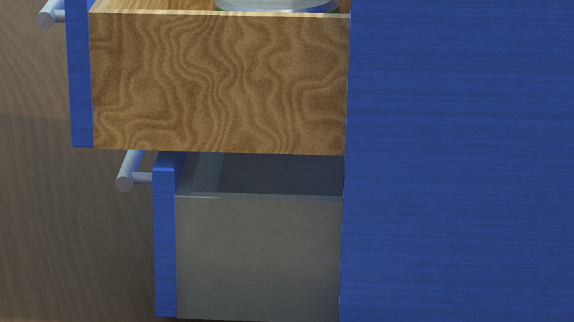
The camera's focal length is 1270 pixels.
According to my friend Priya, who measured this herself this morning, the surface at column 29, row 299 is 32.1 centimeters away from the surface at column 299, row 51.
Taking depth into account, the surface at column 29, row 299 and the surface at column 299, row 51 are 32.1 centimeters apart.
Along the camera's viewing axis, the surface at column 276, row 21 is 89.7 centimeters out.
